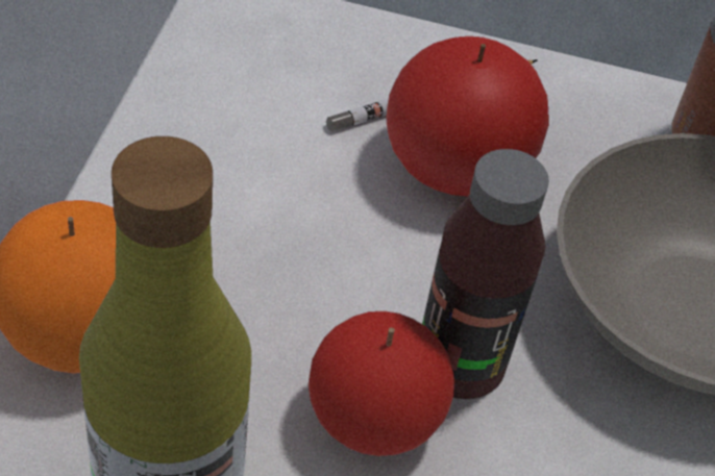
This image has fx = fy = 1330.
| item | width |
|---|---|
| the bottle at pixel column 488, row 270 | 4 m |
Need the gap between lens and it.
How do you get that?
4 m can't be right, so I'll go by the picture.
True size: about 4.3 cm
Opposite edges: (436, 258), (533, 289)
Apparent size = sqrt((533 - 436)^2 + (289 - 258)^2) = 102 px
Distance from the camera = focal length * true size / apparent size = 1330 * 4.3 / 102 = 56.1 cm
